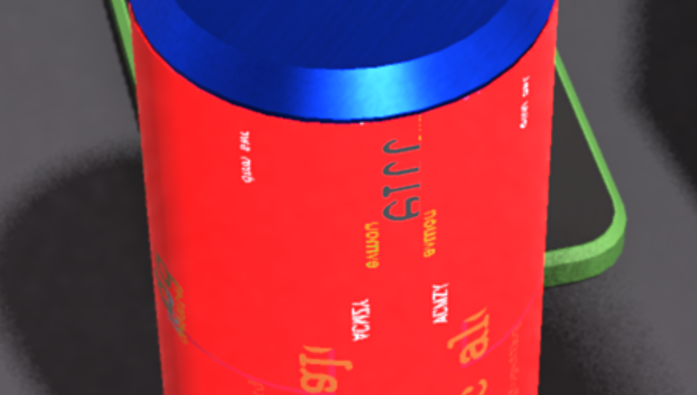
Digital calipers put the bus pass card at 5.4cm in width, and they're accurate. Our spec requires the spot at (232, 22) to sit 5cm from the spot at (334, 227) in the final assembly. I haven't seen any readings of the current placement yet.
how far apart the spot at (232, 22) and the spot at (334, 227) Somewhere around 2.8cm.
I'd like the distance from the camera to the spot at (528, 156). The camera is 36.2cm from the spot at (528, 156).
